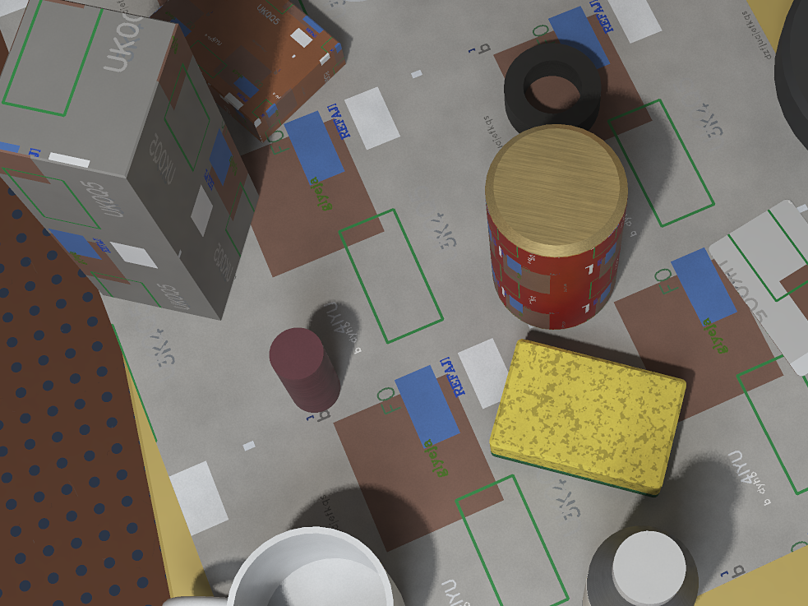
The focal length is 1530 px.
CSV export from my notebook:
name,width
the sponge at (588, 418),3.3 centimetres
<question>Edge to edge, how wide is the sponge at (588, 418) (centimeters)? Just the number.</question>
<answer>3.3</answer>
